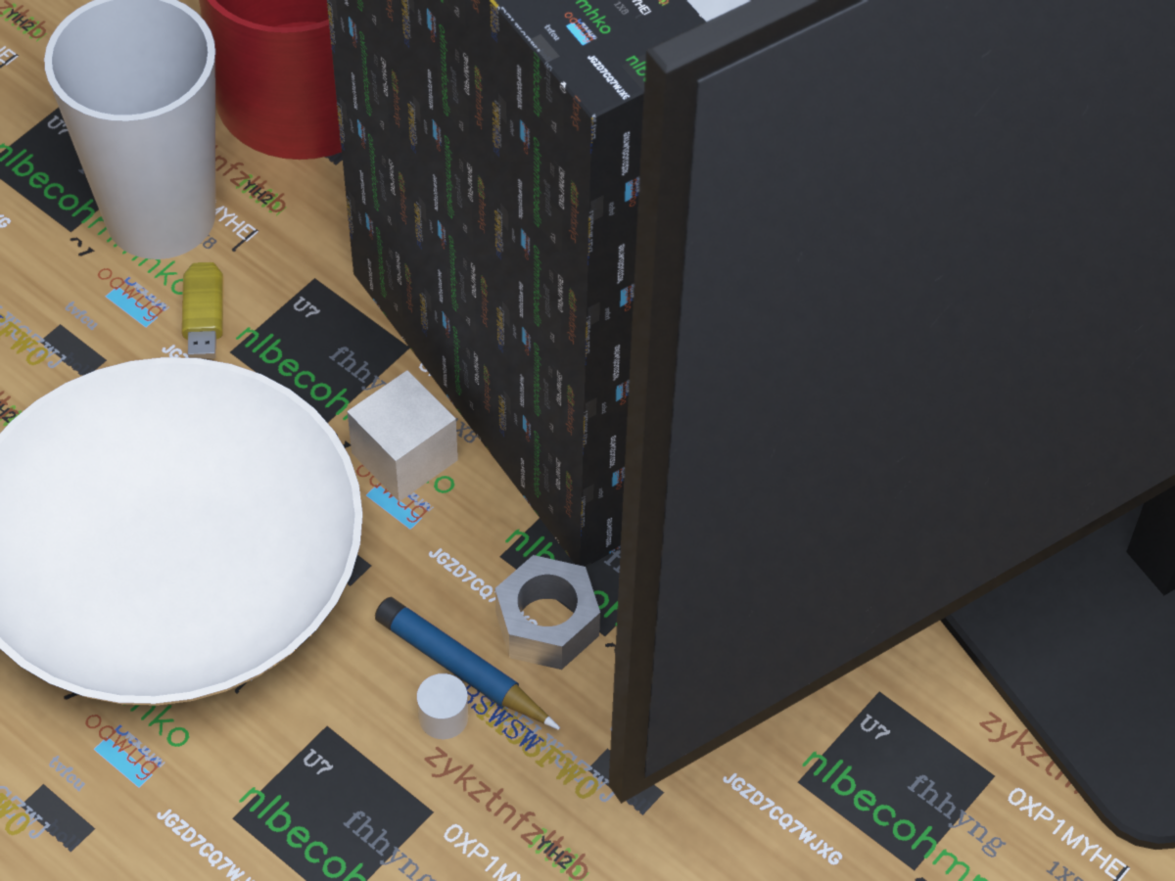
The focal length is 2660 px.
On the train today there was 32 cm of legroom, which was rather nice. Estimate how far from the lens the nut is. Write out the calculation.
Physical size ≈ 4.1 cm
Opposite edges: (500, 627), (595, 597)
Size in the image = √((595 - 500)² + (627 - 597)²) = 100 px
Distance = focal length · physical size / size in the image = 2660 · 4.1 / 100 = 109.1 cm
